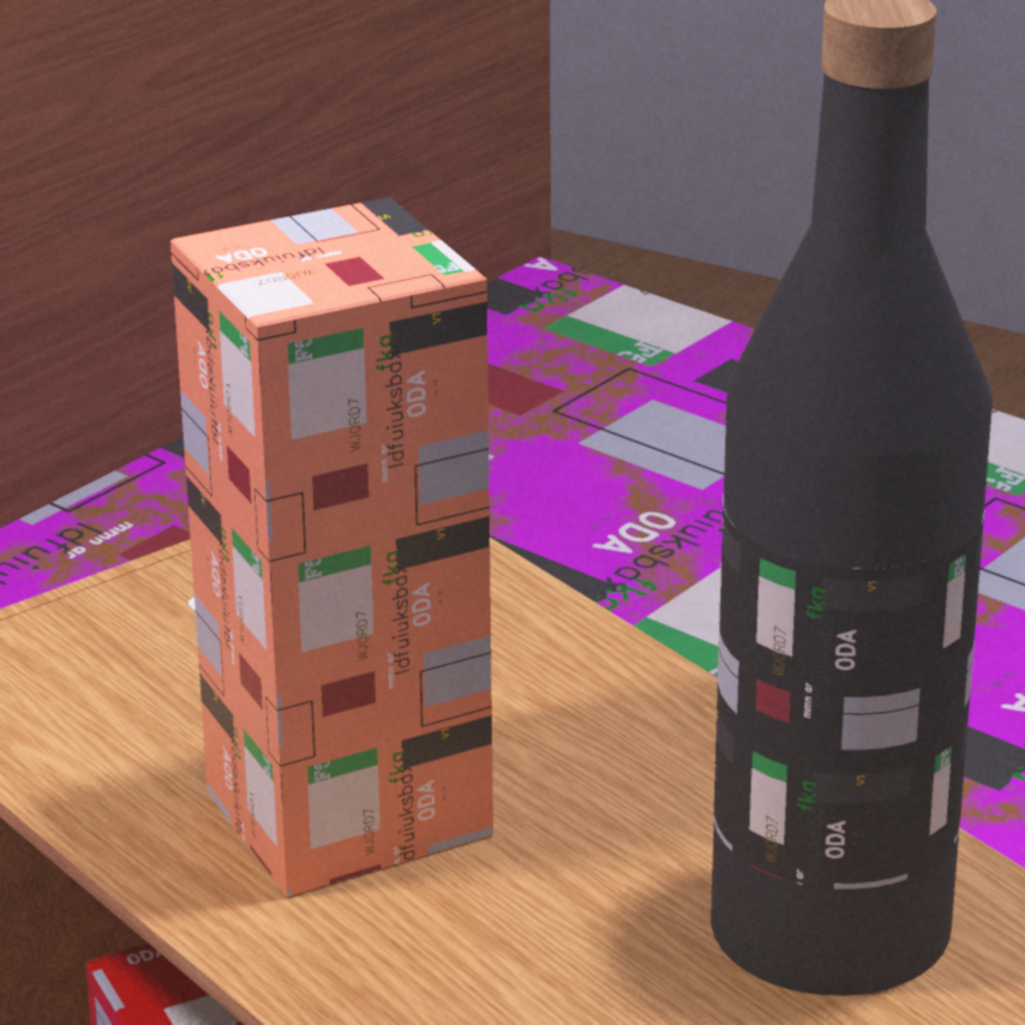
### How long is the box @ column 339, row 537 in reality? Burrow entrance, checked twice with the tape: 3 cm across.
Approximately 21.1 cm

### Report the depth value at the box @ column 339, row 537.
Approximately 91.4 cm

